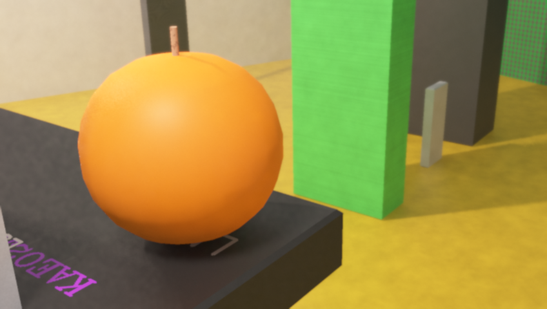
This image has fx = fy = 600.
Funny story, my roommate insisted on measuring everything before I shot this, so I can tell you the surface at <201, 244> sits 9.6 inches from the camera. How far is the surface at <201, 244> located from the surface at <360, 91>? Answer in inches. 61.6 inches.
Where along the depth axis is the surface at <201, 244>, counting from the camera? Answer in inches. 9.6 inches.
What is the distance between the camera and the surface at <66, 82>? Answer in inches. 132.1 inches.
